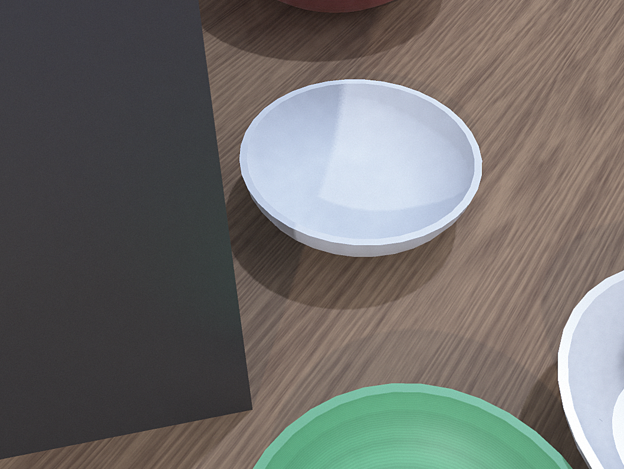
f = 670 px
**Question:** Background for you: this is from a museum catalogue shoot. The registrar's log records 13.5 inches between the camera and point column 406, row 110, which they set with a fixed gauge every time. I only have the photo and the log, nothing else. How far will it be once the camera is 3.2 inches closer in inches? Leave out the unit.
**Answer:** 10.3

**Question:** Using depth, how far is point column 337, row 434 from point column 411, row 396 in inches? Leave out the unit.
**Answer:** 1.2

